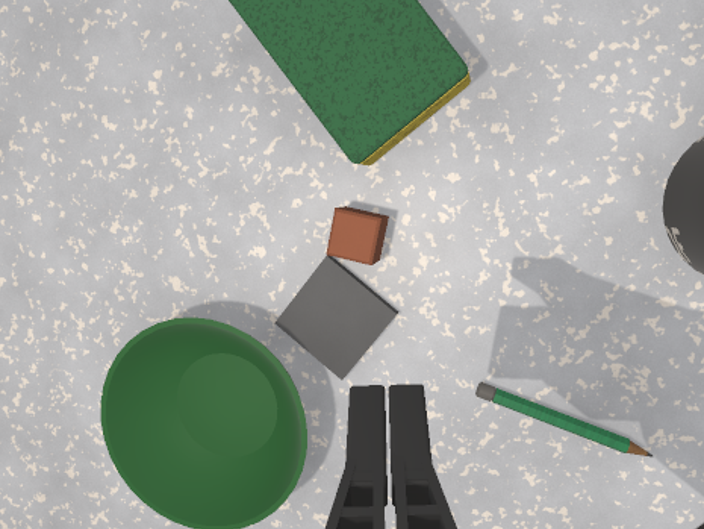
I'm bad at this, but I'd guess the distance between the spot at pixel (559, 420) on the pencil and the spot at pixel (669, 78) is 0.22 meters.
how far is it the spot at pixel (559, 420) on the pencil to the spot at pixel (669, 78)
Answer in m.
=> 0.166 meters
